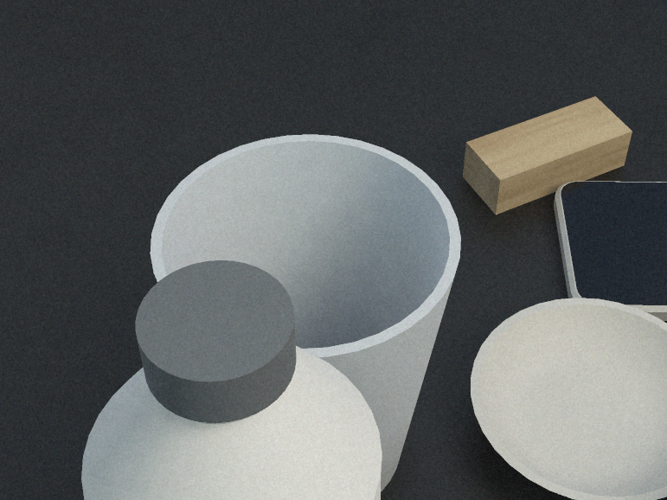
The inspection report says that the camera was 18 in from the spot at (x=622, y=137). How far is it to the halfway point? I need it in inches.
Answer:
That comes to 9 in.
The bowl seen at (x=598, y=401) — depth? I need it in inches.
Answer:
The z-distance from the camera to the bowl seen at (x=598, y=401) is 15.1 in.
